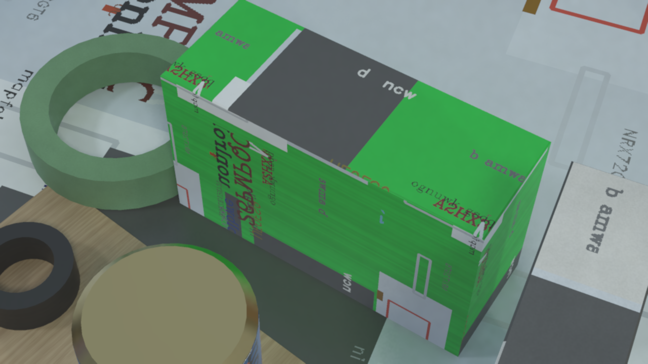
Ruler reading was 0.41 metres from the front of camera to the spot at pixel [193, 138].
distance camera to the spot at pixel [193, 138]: 0.41 metres
